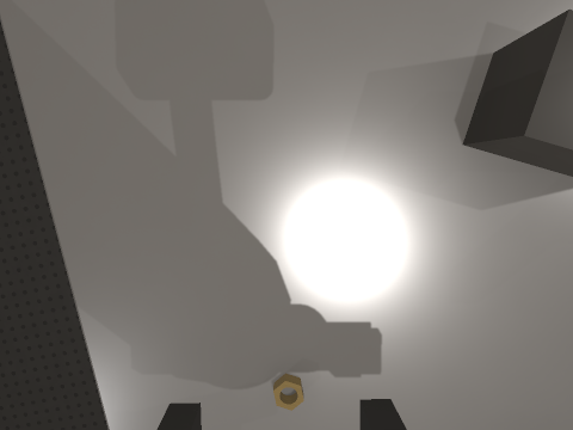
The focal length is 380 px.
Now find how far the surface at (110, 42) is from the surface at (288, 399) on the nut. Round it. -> 18 cm.
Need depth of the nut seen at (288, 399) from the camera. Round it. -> 18 cm.
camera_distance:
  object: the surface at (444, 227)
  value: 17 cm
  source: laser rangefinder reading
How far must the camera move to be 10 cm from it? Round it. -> 7 cm.
